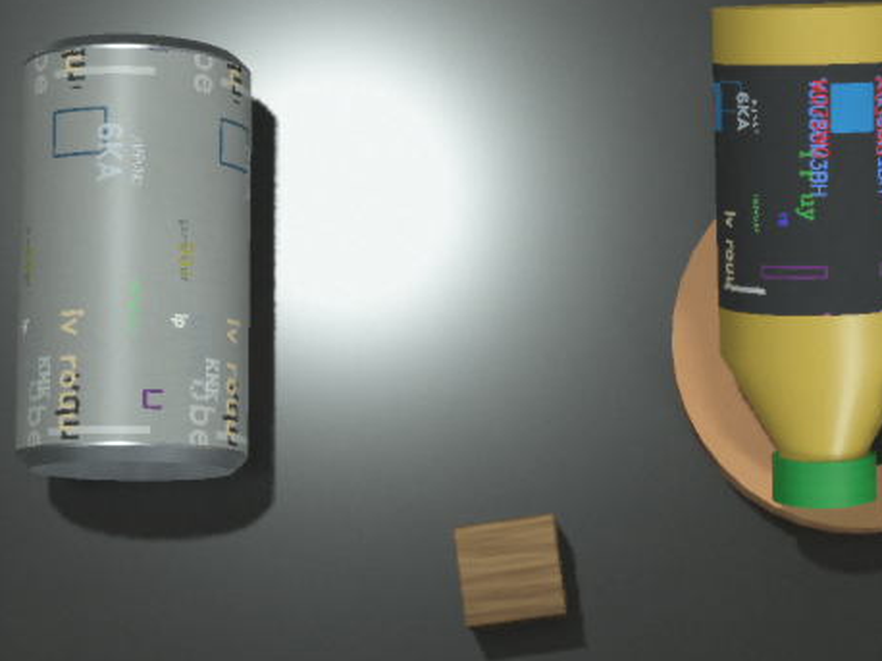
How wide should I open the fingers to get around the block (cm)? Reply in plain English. I'd put it at 3 centimetres.
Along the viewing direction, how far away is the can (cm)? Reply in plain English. Approximately 78.7 centimetres.
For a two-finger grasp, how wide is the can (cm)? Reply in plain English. It measures about 6.5 centimetres.
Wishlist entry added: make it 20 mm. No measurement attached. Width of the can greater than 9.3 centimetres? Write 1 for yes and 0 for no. 0
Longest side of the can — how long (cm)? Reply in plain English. It's 12.6 centimetres long.
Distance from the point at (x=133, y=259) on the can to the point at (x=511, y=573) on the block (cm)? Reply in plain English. ~14 centimetres
